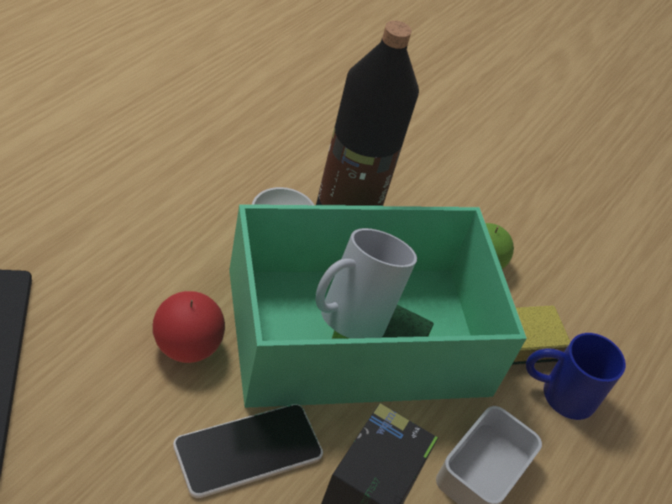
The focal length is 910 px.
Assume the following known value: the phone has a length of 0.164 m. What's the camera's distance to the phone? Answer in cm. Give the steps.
Actual span = 16.4 cm (as stated)
Edges: (182, 469), (312, 429)
Span in pixels = sqrt((312 - 182)**2 + (469 - 429)**2) = 136 px
Depth = focal length * actual span / span in pixels = 910 * 16.4 / 136 = 109.7 cm
